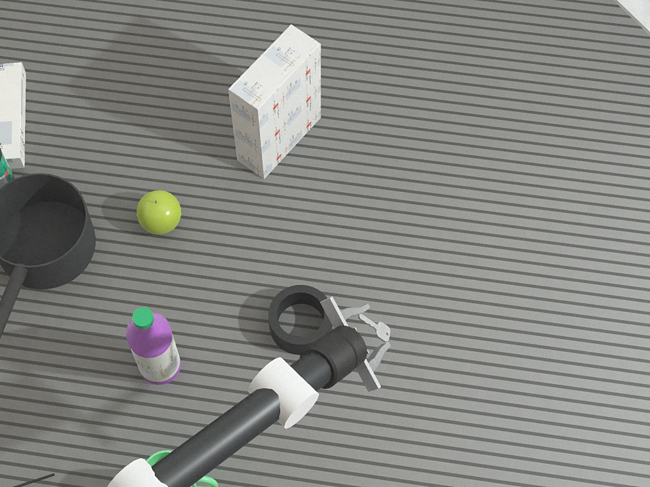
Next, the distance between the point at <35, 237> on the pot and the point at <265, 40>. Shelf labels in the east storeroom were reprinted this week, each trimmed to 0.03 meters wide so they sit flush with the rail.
Around 0.55 meters
